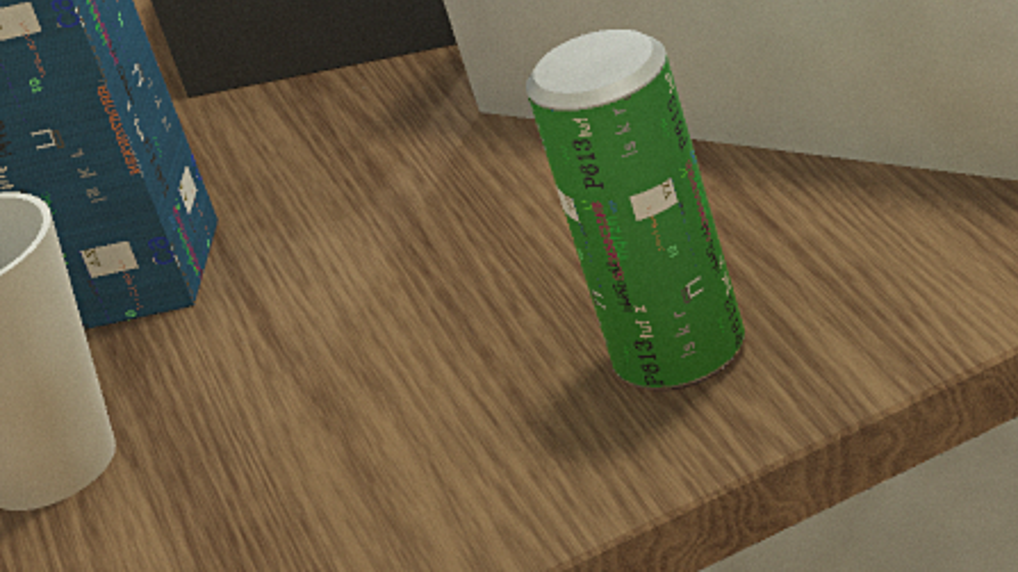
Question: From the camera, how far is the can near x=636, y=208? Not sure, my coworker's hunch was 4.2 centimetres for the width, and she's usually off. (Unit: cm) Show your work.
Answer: Physical size ≈ 5.1 cm
Endpoints: (570, 229), (704, 191)
Size in pixels = √((704 − 570)² + (229 − 191)²) = 139 px
Focal length ≈ 2590 px
Distance from the camera = focal length × physical size ÷ size in pixels = 2590 × 5.1 ÷ 139 = 95.0 cm
